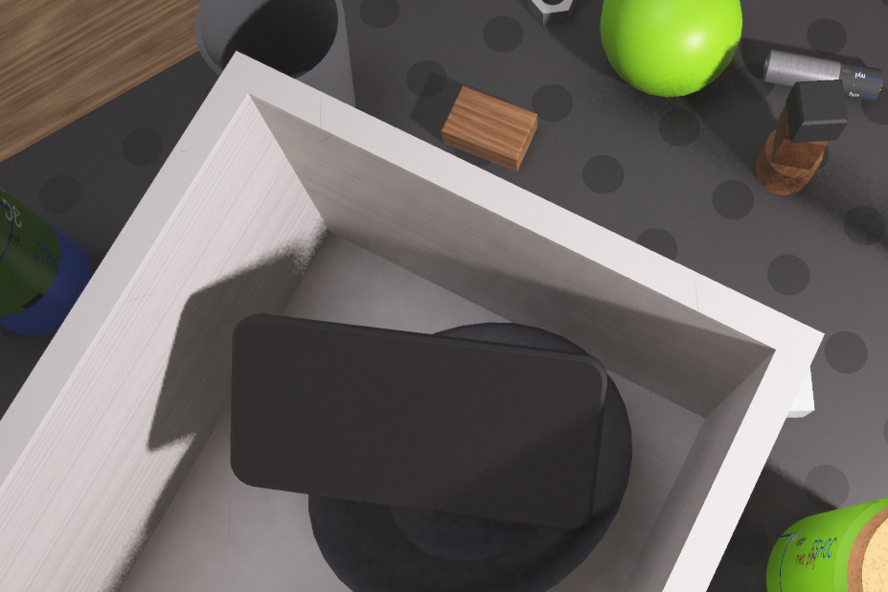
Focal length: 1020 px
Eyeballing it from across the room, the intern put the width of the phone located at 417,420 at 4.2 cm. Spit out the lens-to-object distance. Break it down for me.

Physical size ≈ 7.7 cm
Edges: (402, 506), (423, 333)
Size in pixels = √((423 − 402)² + (506 − 333)²) = 174 px
Distance from the camera = focal length × physical size ÷ size in pixels = 1020 × 7.7 ÷ 174 = 45.1 cm
